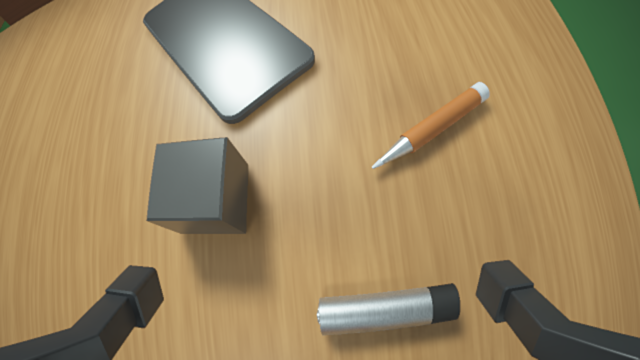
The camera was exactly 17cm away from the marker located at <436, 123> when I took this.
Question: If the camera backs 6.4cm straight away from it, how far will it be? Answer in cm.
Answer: 23.4

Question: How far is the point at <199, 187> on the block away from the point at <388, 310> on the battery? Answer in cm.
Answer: 10

